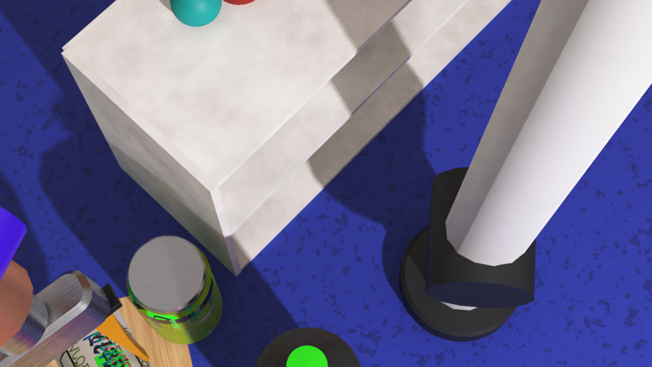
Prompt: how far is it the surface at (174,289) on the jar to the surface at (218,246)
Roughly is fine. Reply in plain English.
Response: Roughly 10 cm.

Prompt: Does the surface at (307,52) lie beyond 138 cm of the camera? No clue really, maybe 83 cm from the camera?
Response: nope

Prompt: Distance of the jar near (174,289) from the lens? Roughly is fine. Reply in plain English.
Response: 95 cm, roughly.

